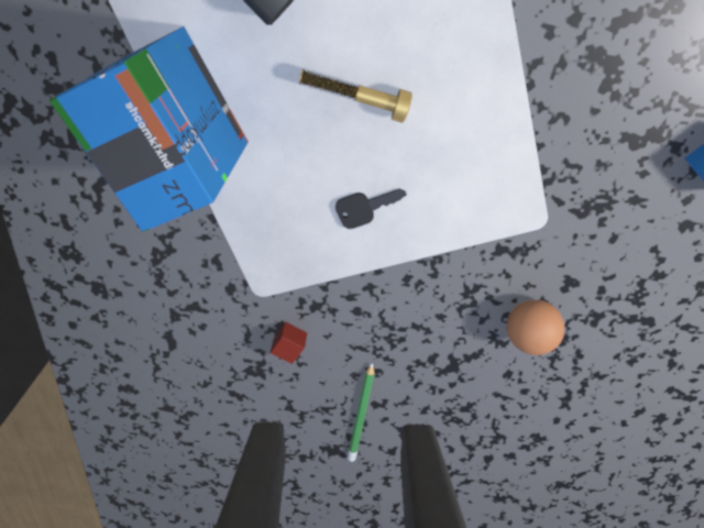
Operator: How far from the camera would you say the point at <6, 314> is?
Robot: 84.9 cm.
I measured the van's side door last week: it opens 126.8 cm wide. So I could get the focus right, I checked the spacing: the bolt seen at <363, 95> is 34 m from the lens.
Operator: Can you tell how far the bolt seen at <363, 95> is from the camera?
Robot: About 34.3 cm, going by the photo. Is 34 m a typo?
